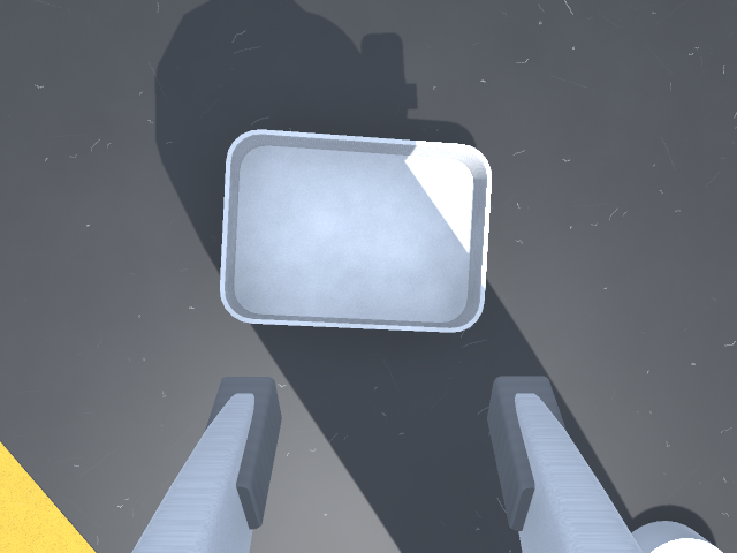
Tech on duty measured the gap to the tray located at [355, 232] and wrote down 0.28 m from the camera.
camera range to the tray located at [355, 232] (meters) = 0.28
